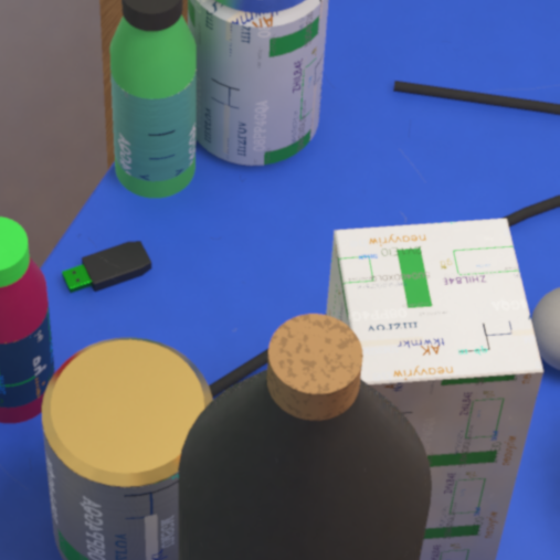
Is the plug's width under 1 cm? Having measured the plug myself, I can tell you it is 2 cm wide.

no

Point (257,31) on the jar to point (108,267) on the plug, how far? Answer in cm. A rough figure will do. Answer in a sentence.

I get 15 cm.

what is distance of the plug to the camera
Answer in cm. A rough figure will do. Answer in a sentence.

That's 103 cm.

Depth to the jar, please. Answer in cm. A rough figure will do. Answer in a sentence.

It's 99 cm away.

